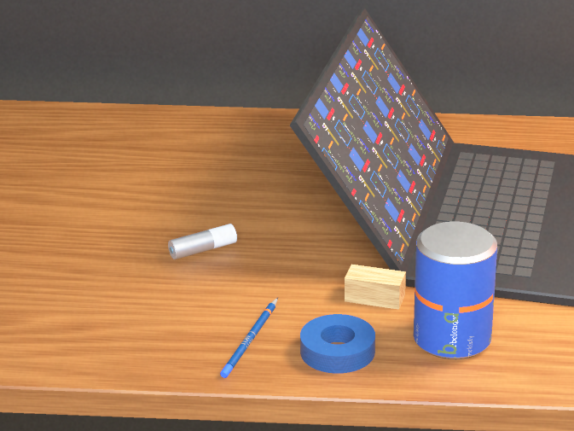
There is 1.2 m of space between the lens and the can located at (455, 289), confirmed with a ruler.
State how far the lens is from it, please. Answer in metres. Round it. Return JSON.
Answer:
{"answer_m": 1.2}
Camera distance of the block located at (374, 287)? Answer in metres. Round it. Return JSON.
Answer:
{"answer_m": 1.3}
